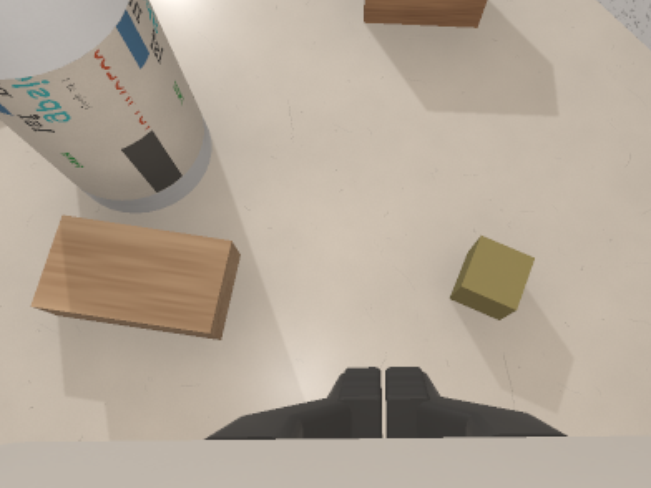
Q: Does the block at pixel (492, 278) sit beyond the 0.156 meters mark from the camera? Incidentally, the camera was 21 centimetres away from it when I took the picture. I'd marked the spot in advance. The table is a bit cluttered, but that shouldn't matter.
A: Yep.
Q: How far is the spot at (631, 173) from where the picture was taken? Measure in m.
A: The depth is 0.25 meters.
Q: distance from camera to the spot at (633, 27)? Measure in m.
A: Depth: 0.542 meters.
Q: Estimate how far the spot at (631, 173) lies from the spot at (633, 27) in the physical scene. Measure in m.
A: I get 0.399 meters.
